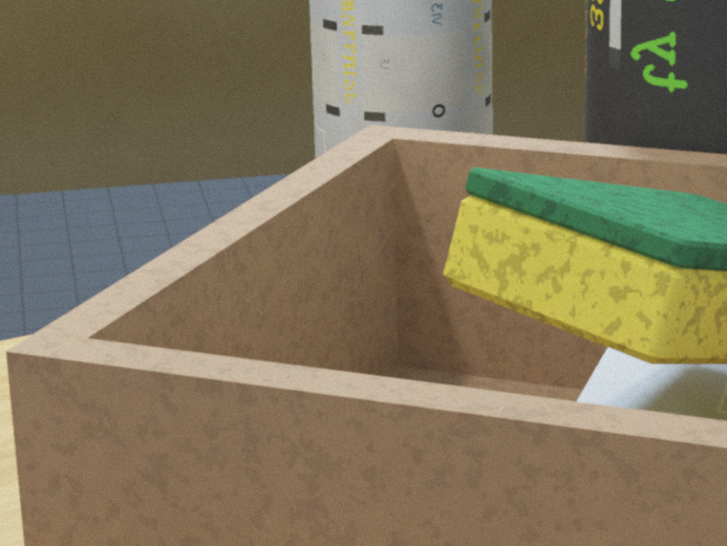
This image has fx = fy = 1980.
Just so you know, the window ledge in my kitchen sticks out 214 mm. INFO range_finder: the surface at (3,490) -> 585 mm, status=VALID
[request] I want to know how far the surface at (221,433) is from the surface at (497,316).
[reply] 209 mm
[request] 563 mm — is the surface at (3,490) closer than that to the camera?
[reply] no
